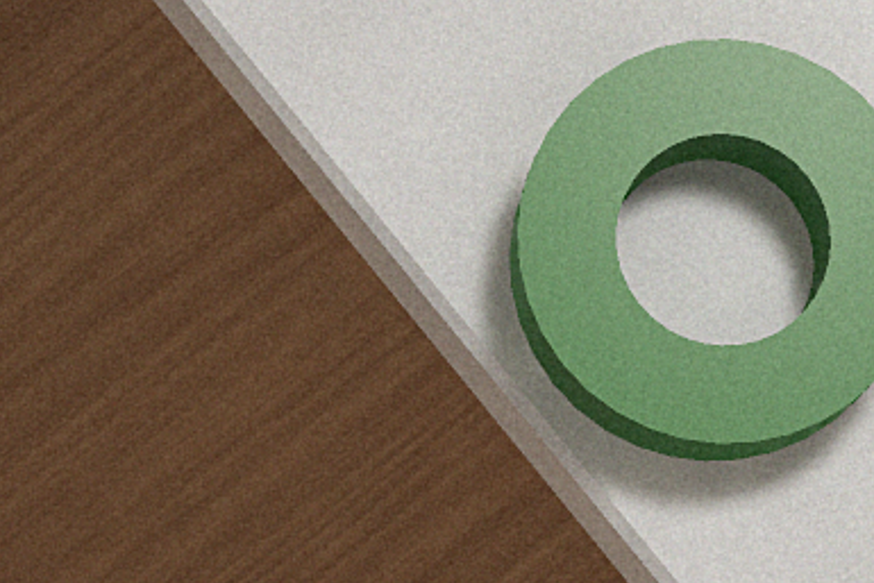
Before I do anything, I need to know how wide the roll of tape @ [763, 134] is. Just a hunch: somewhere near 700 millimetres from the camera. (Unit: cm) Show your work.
Distance: about 65.6 cm
Edges: (568, 396), (863, 101)
Apparent size = sqrt((863 - 568)^2 + (396 - 101)^2) = 417 px
Focal length: about 4400 px
Actual size = distance * apparent size / focal length = 65.6 * 417 / 4400 = 6.2 cm
